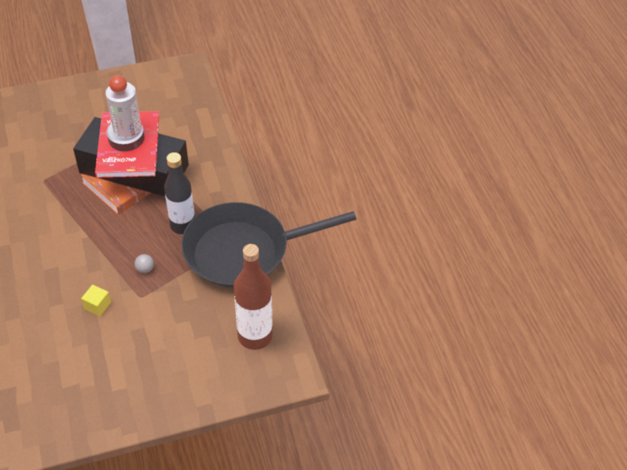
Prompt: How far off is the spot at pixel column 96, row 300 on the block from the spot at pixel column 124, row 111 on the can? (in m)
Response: Roughly 0.43 m

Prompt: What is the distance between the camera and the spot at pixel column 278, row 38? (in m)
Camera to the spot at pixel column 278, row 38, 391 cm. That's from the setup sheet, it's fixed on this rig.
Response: 3.91 m

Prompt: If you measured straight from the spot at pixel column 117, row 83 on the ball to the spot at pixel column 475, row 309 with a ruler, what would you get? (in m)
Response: Roughly 1.47 m

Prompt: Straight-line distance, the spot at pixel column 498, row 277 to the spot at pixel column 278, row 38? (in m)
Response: Roughly 1.39 m

